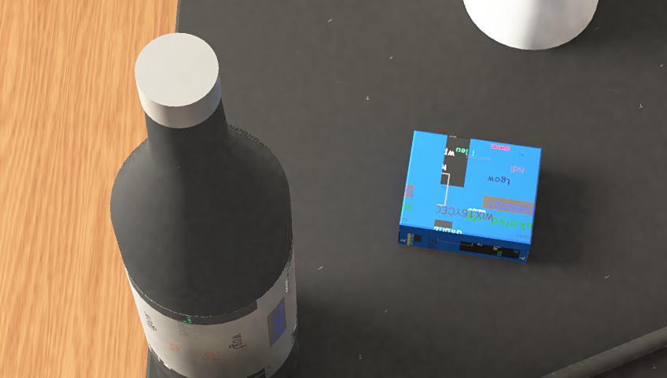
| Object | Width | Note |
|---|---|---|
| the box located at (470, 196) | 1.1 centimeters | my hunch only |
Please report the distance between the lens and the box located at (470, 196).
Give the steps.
Physical span: about 6.8 cm
Endpoints: (406, 187), (535, 205)
Span in pixels = sqrt((535 - 406)^2 + (205 - 187)^2) = 130 px
Focal length: about 1650 px
Distance = focal length * physical span / span in pixels = 1650 * 6.8 / 130 = 86.3 cm
